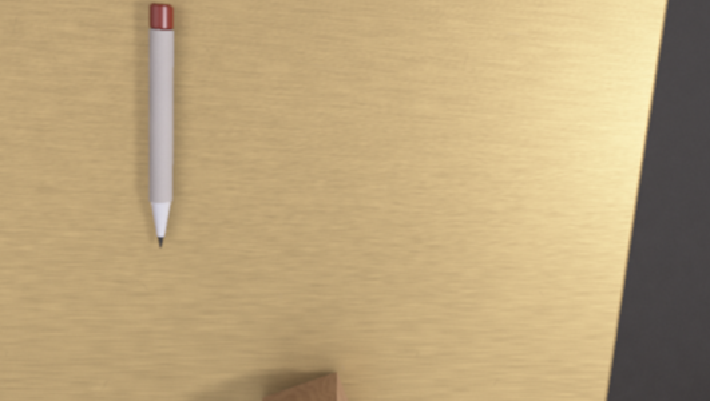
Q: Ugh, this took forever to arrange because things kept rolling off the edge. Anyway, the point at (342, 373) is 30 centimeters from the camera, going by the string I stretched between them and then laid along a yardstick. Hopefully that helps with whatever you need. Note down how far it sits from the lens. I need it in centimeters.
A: 30
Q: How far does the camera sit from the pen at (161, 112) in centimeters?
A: 25.8
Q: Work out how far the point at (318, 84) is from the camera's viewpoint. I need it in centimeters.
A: 26.4
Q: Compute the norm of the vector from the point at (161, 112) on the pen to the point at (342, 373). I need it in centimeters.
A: 13.5
